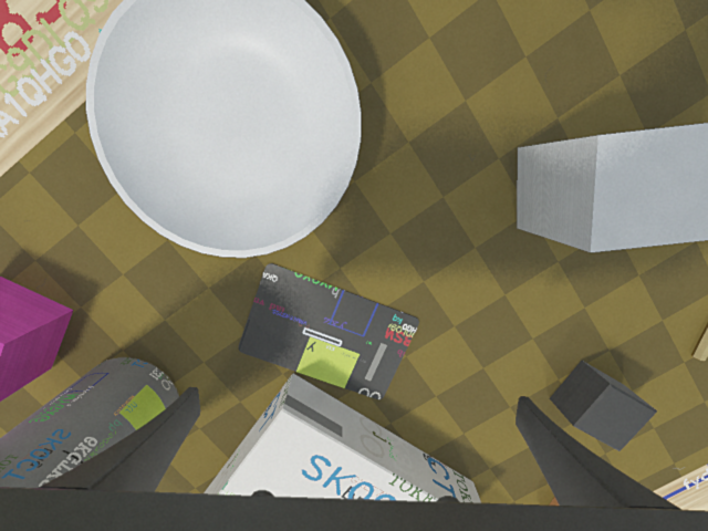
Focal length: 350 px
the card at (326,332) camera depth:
7.4 in
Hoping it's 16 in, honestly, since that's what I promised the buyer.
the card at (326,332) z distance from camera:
7.4 in
